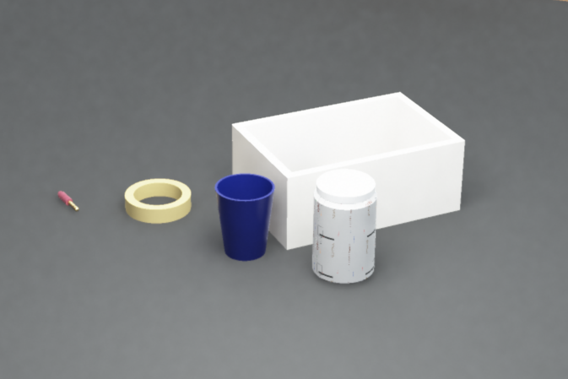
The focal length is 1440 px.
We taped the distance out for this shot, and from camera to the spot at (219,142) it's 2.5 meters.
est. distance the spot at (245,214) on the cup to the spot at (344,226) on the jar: 0.16 meters.
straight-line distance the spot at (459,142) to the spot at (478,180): 0.17 meters.
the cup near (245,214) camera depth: 2.09 meters.
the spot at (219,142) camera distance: 2.5 meters.
